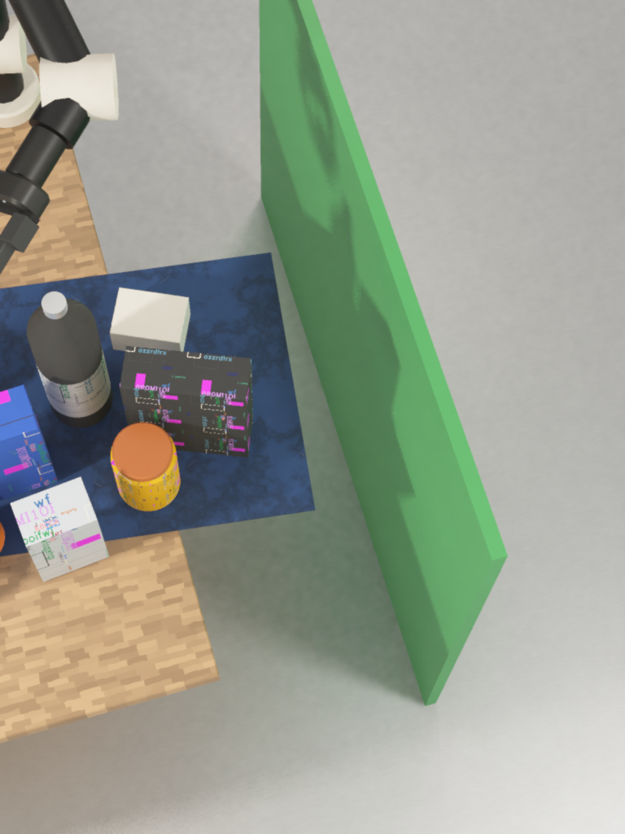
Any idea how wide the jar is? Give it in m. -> Looks like 0.08 m.
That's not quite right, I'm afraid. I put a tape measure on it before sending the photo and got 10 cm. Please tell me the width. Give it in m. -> It's 0.1 m, as stated.
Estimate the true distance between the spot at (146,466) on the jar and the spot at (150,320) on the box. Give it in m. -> Straight line: 0.31 m.
